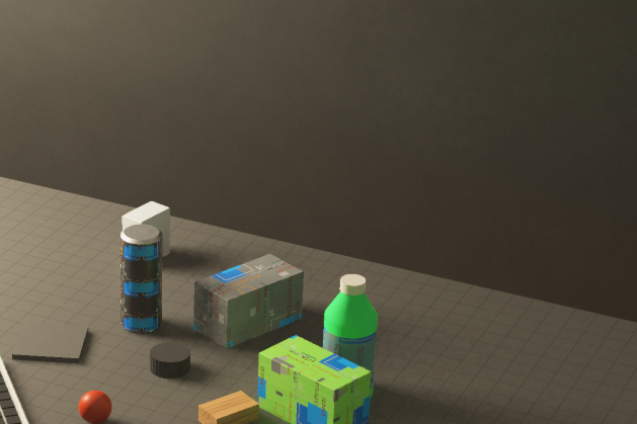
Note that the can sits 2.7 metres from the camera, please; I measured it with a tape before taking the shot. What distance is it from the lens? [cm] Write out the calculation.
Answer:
Distance from the camera = 270.0 cm (as stated)
There's nothing to calculate: the depth is 270.0 cm.
